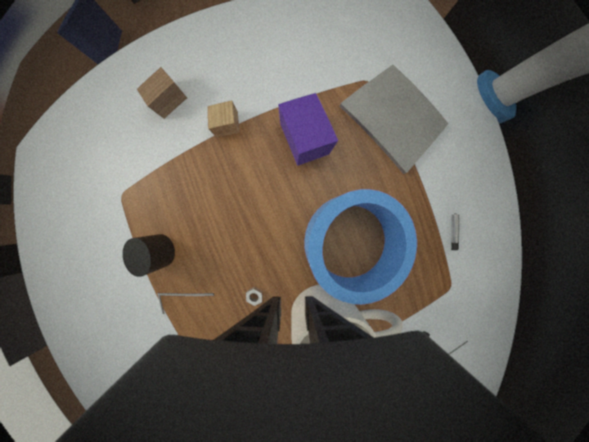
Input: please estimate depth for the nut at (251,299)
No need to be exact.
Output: around 22 cm
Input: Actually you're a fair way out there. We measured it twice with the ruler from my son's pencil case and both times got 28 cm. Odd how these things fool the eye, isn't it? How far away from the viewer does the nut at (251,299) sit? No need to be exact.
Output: 28 cm
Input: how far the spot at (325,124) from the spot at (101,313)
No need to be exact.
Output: around 49 cm
